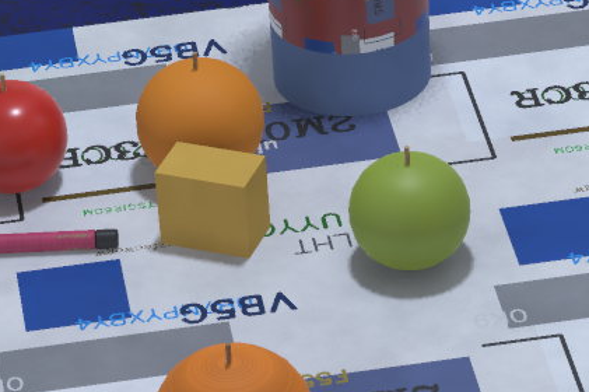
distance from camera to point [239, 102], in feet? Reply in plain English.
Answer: In camera coordinates, point [239, 102] has a depth of 6.3 feet.
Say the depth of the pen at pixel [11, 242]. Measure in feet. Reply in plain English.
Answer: Along the camera's viewing axis, the pen at pixel [11, 242] is 6.2 feet out.
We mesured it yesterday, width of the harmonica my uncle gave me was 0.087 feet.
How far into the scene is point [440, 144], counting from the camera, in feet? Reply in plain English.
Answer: Seen from the camera, point [440, 144] lies at a depth of 6.4 feet.
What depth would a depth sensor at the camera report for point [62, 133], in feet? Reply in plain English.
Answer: The scene depth at point [62, 133] is 6.3 feet.
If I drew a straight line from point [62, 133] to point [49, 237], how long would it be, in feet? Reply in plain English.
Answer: The distance from point [62, 133] to point [49, 237] is 0.2 feet.
